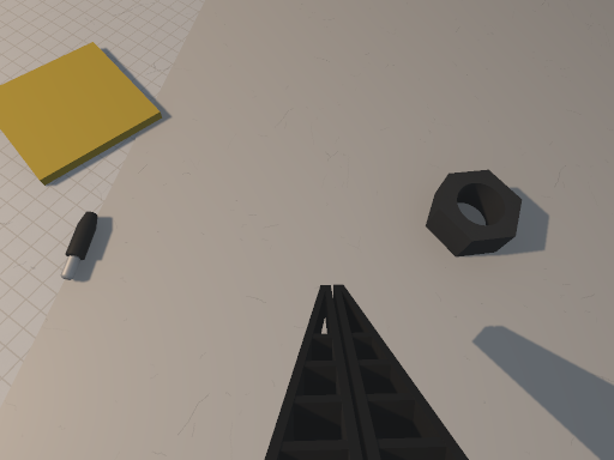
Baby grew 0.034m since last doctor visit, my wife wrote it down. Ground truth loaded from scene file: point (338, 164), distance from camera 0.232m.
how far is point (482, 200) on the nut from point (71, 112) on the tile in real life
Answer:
0.231m
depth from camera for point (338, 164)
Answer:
0.232m
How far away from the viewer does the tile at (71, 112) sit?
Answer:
0.228m
